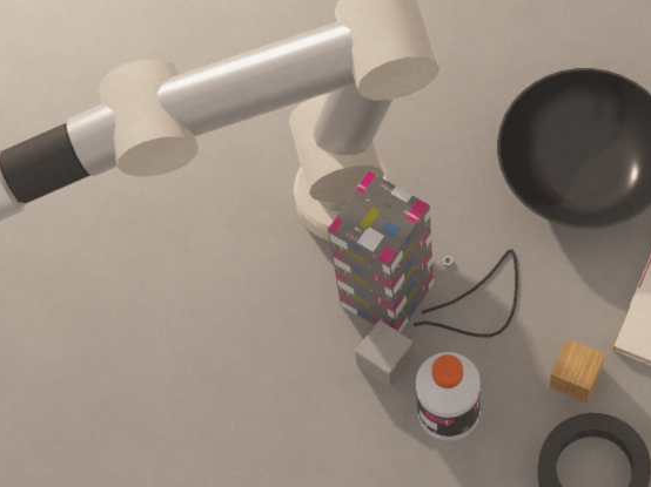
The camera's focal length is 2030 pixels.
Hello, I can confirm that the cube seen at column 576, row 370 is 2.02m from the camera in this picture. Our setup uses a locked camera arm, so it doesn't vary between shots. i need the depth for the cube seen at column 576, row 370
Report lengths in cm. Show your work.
Depth = 202.0 cm (your figure)
Answer: 202.0 cm
